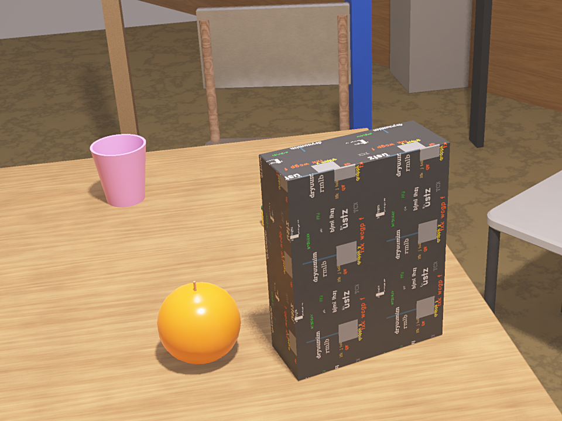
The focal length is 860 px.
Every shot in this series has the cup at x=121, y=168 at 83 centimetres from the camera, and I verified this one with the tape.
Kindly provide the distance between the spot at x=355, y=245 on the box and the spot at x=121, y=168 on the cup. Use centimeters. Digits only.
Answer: 33.6
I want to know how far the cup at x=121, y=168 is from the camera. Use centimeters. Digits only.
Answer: 83
